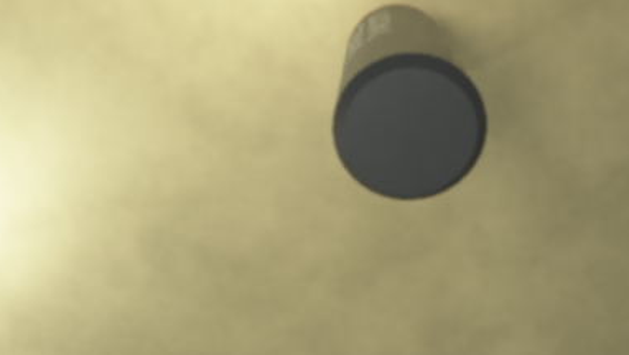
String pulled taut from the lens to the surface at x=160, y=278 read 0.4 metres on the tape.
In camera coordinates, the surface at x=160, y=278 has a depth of 0.4 metres.
